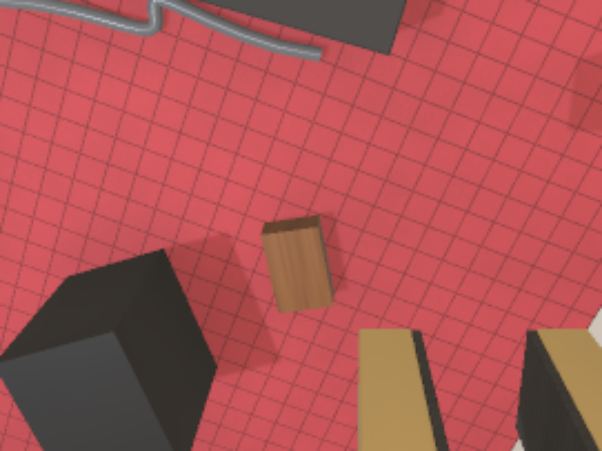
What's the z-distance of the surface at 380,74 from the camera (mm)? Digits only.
220
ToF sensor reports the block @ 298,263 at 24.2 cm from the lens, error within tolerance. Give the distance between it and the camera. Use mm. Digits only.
242
